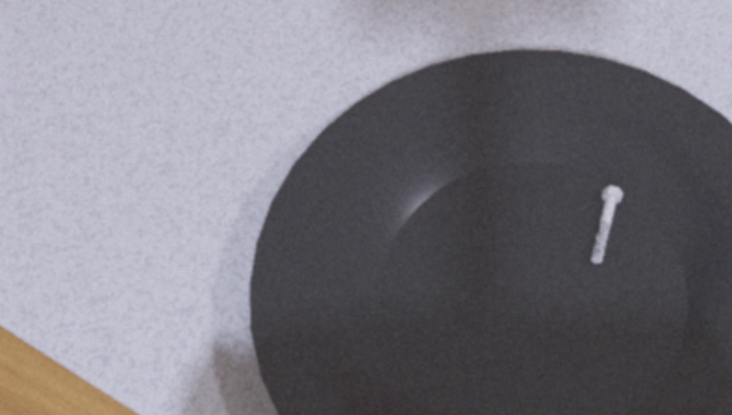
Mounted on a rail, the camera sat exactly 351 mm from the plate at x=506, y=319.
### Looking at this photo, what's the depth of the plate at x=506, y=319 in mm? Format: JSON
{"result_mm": 351}

